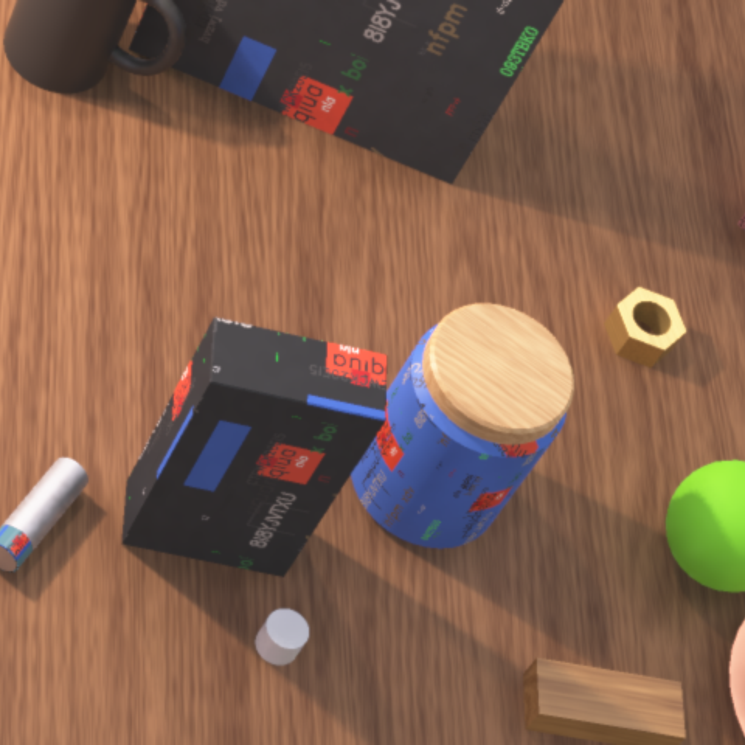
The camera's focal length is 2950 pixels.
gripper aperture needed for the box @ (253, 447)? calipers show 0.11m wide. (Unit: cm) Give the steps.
True size = 11.0 cm, as given
So the width is 11.0 cm.
